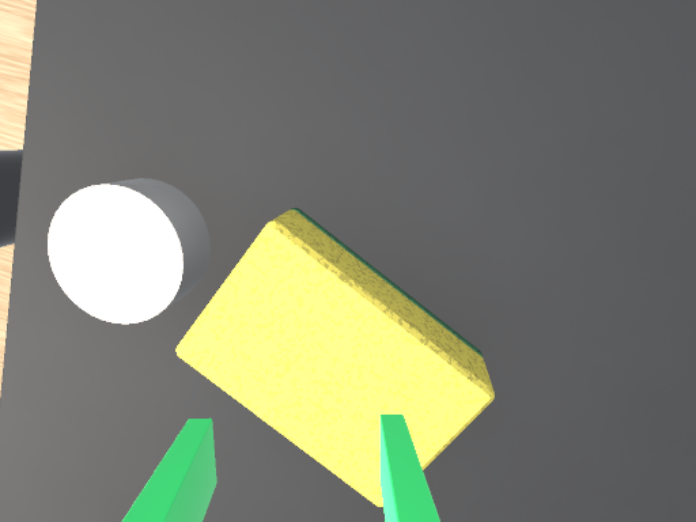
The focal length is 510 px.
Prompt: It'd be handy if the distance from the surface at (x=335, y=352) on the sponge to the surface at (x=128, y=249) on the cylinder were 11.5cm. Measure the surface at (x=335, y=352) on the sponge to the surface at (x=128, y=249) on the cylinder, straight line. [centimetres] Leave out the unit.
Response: 9.2

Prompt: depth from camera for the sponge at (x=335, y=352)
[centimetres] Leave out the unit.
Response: 19.2

